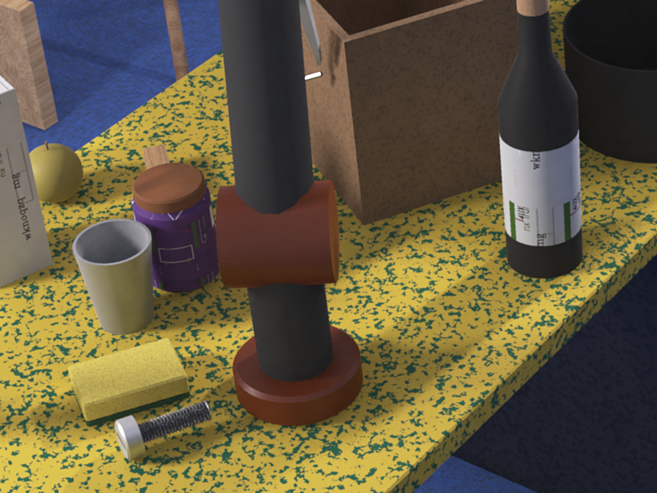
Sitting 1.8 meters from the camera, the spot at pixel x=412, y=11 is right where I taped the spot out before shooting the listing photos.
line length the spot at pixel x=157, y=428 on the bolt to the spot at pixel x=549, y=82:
0.37 meters
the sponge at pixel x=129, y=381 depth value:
1.46 meters
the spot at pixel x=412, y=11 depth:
1.8 meters
